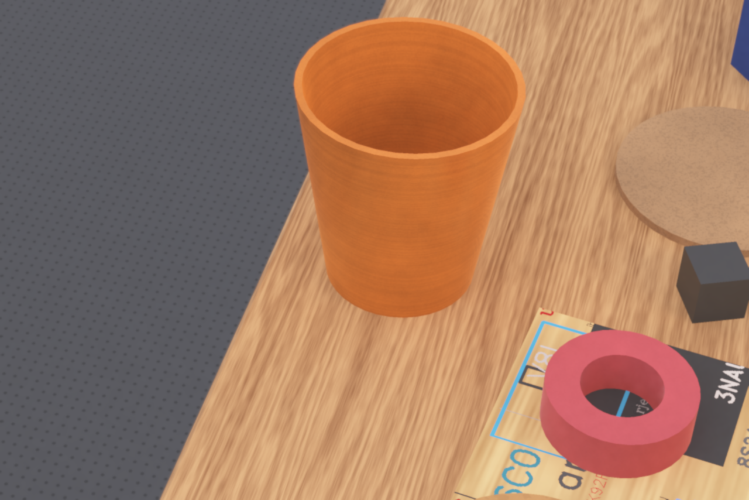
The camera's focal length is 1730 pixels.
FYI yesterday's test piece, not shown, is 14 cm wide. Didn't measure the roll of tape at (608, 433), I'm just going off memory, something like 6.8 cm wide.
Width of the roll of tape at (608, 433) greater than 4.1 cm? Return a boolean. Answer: true
